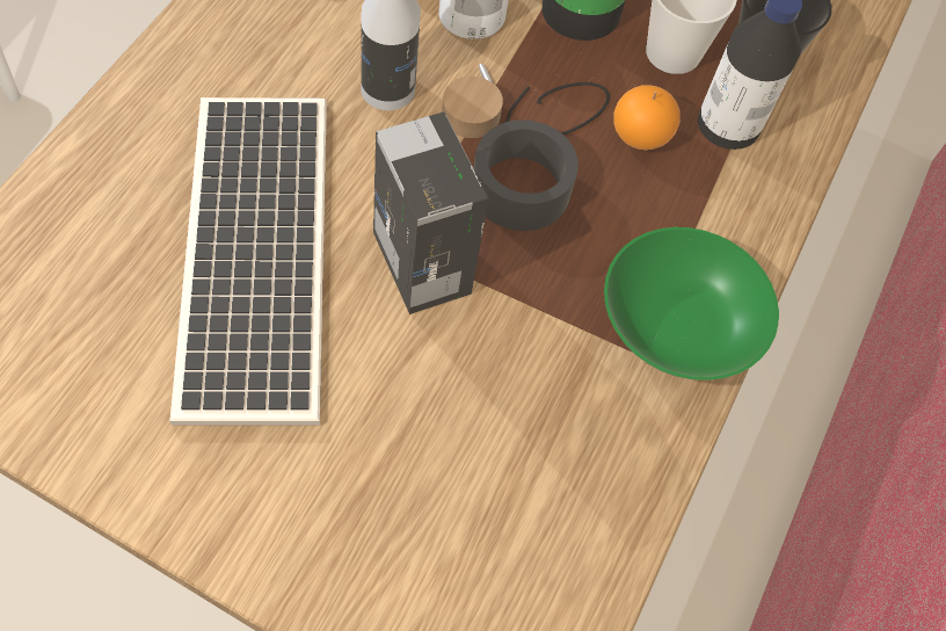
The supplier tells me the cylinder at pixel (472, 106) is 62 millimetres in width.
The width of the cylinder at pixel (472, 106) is 62 millimetres.
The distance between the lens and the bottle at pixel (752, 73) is 1086 millimetres.
